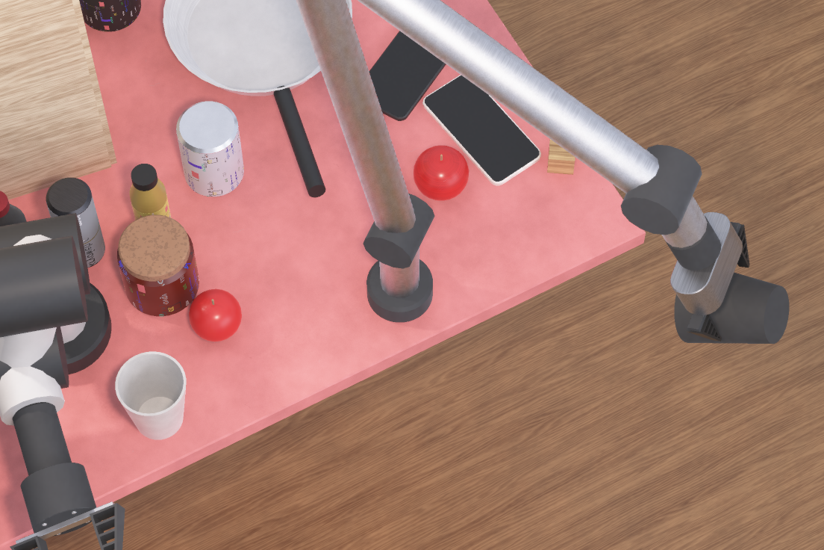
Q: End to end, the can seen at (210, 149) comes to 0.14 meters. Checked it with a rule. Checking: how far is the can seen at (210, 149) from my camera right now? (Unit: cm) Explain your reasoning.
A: True size ~ 14.0 cm, as given
Endpoints: (203, 101), (217, 196)
Size in pixels = sqrt((217 - 203)**2 + (196 - 101)**2) = 96 px
Focal length ~ 2160 px
Distance from the camera = focal length * true size / size in pixels = 2160 * 14.0 / 96 = 315.0 cm
